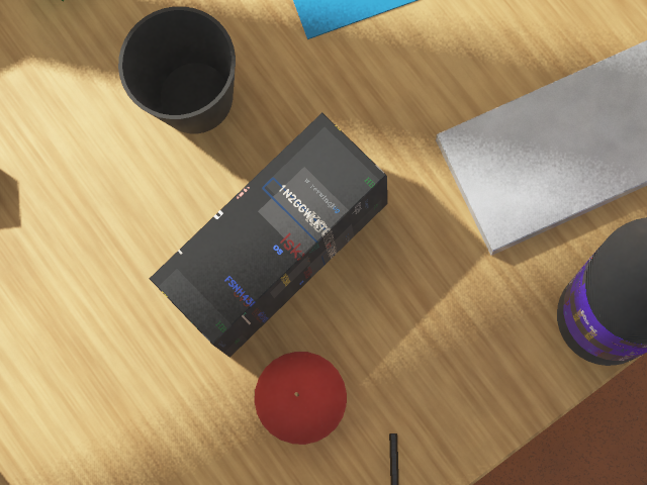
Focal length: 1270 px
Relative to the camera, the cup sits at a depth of 1019 mm.
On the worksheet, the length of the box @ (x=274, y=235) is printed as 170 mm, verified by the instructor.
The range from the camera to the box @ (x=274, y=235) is 894 mm.
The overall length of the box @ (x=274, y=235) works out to 170 mm.
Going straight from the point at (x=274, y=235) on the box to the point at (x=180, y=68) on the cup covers 200 mm.
